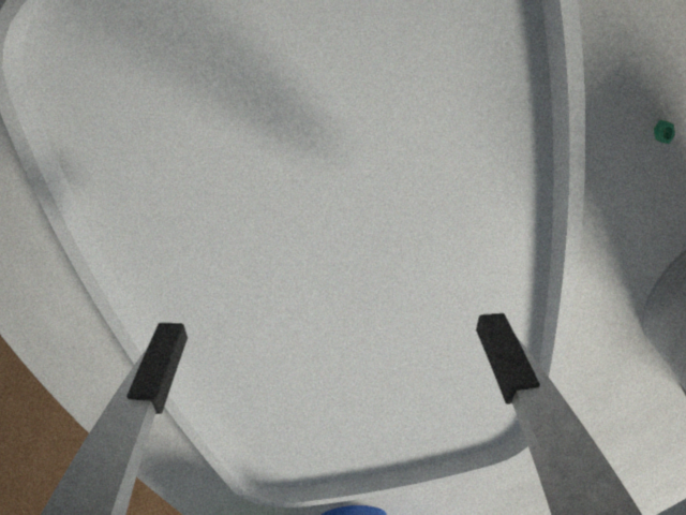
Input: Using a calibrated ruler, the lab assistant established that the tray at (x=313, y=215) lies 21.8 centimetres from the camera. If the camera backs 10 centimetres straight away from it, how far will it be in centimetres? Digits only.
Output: 31.8
